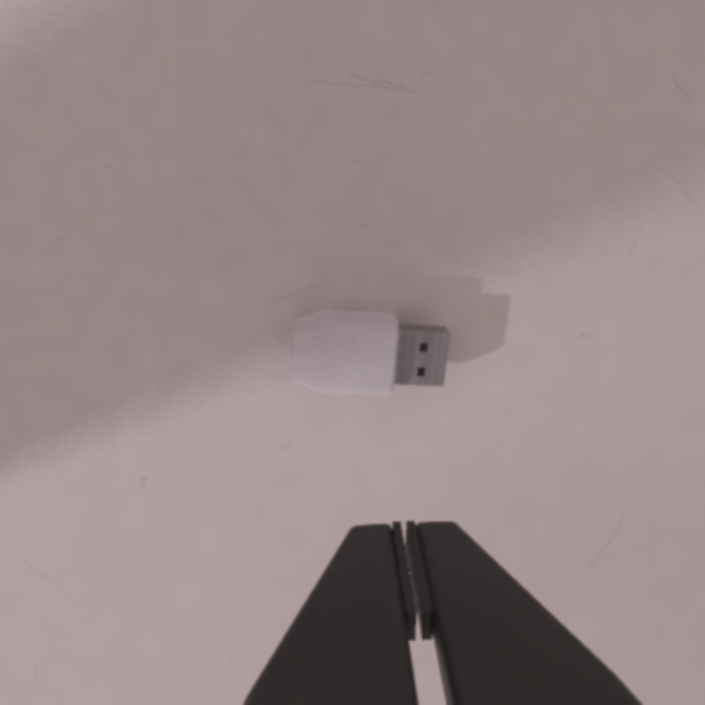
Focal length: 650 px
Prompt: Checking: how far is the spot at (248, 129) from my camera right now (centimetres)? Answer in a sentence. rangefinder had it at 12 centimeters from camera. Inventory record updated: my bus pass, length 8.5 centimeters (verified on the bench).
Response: The spot at (248, 129) sits 12 centimeters from the camera.

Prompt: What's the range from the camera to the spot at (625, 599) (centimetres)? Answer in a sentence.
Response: The spot at (625, 599) sits 16 centimeters from the camera.

